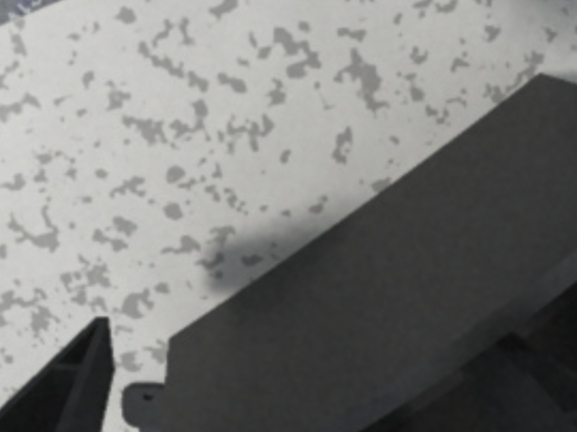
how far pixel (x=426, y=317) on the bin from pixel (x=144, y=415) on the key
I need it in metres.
around 0.127 meters

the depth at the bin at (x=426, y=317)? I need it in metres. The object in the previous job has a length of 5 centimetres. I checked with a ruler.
around 0.128 meters

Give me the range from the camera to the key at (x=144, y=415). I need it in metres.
around 0.205 meters

